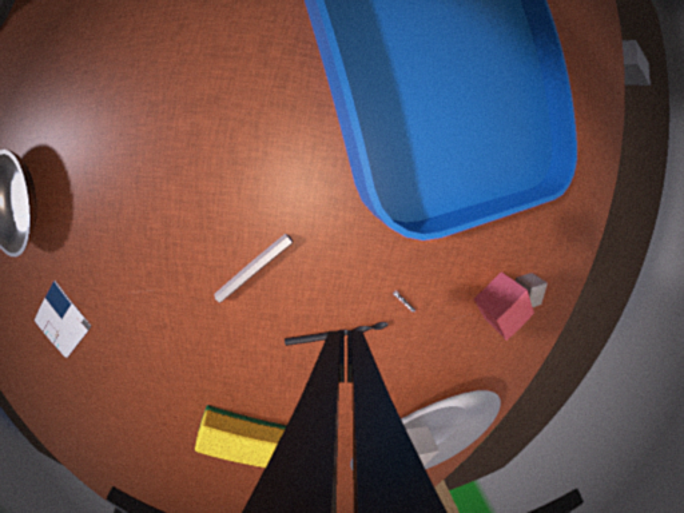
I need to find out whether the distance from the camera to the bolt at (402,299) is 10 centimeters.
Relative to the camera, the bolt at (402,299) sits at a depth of 19.3 centimeters.
